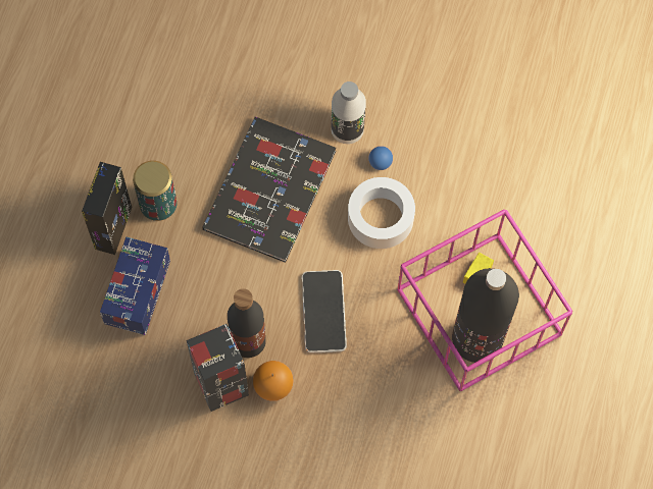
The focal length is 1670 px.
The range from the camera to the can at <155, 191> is 2.8 metres.
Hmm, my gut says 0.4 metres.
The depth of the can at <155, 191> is 2.8 metres.
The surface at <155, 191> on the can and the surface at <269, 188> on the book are 0.2 metres apart.
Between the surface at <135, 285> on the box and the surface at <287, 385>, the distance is 0.3 metres.
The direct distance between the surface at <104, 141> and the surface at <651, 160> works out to 1 metre.
